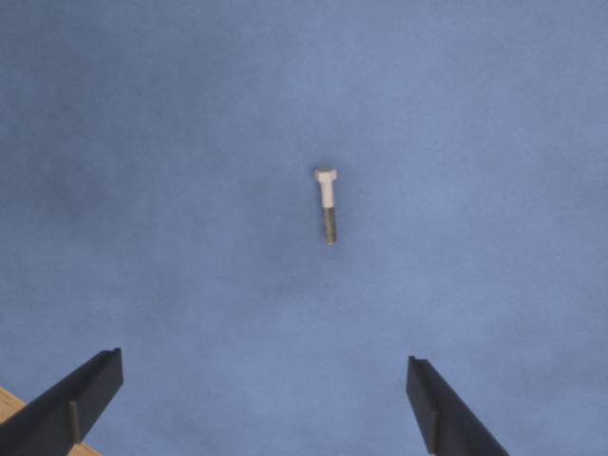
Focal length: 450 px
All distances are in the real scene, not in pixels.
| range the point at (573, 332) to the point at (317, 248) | 101mm. |
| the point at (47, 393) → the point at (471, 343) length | 147mm. |
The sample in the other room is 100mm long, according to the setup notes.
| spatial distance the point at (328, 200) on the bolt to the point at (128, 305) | 105mm. |
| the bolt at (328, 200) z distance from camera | 154mm. |
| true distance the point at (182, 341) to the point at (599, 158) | 175mm. |
